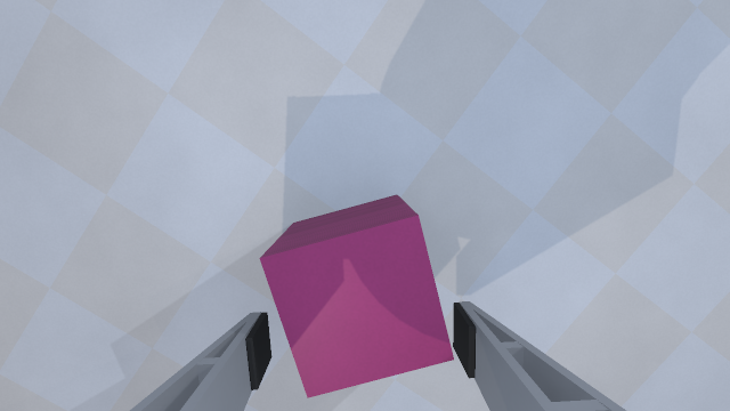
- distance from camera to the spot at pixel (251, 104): 4.4 in
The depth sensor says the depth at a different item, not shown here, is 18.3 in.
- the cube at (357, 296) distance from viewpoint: 3.1 in
